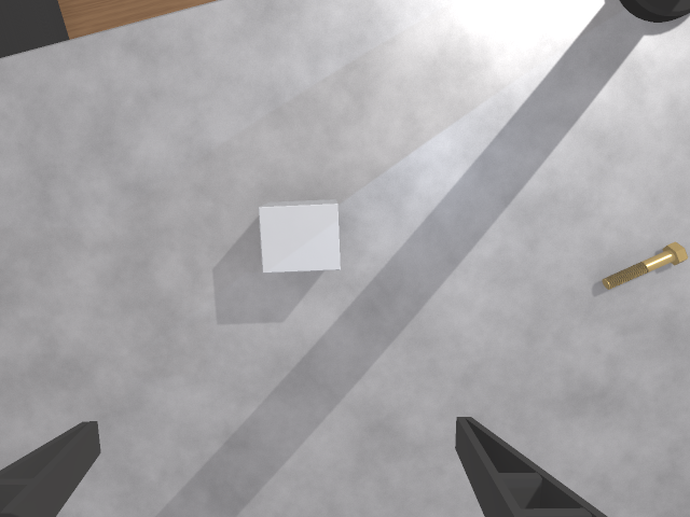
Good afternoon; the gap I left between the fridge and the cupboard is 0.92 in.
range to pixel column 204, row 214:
18.5 in
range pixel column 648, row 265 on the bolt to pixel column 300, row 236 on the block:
13.1 in
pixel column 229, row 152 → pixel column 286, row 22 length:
5 in
